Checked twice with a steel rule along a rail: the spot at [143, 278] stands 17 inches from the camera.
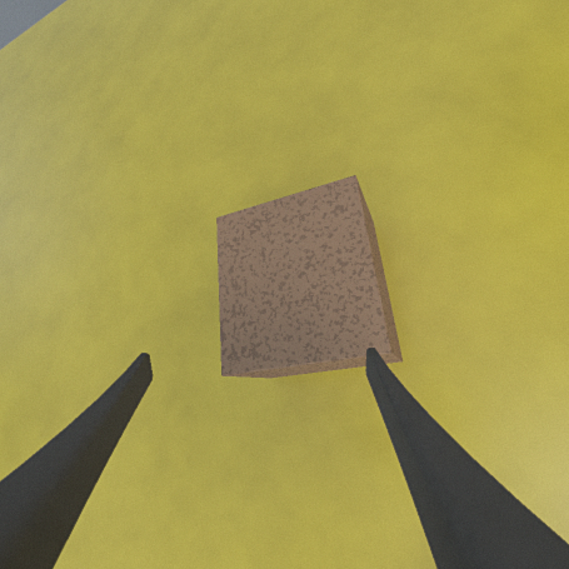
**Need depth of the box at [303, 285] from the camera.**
9.9 inches

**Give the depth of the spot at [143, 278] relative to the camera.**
17 inches

